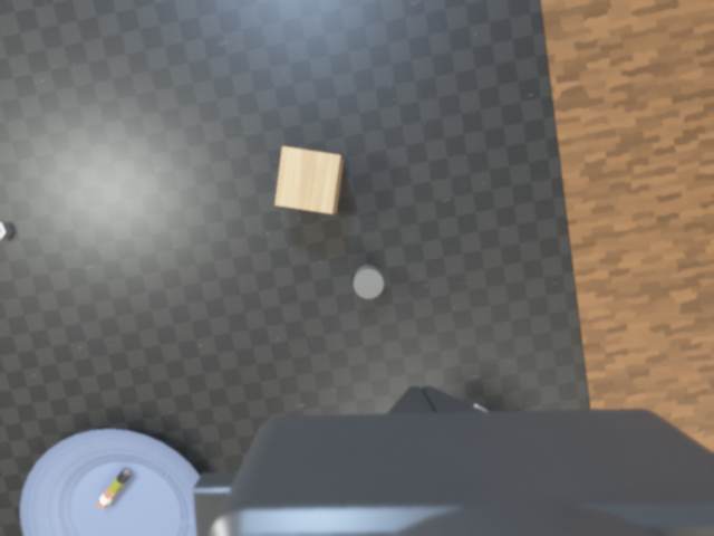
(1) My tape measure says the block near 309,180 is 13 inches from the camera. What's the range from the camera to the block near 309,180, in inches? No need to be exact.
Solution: 13 inches
